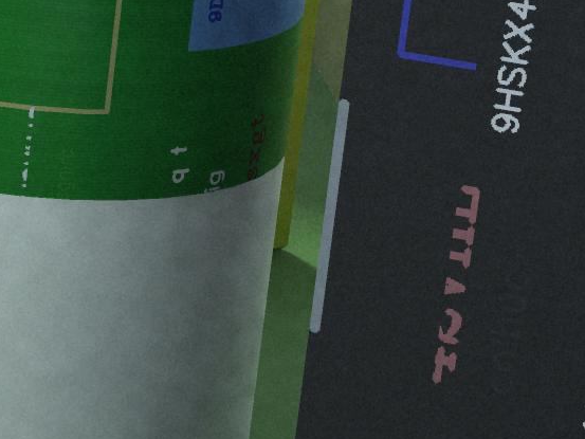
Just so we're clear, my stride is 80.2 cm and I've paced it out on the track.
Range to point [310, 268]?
52.2 cm
